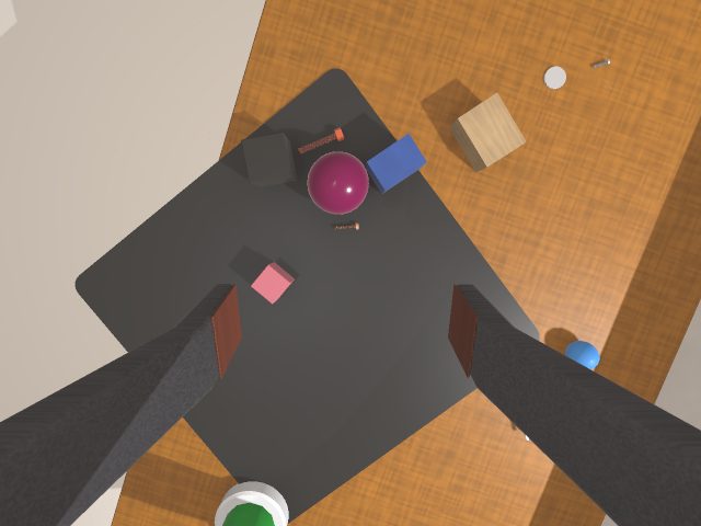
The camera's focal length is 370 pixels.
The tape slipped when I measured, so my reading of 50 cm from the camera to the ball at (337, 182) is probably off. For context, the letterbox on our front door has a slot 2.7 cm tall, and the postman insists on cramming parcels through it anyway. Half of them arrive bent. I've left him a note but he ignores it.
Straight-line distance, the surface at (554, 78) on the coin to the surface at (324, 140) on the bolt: 27.1 cm.
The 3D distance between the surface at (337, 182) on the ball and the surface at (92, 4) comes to 140.3 cm.
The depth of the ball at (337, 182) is 36.5 cm.
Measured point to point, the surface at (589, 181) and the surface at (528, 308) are 16.4 cm apart.
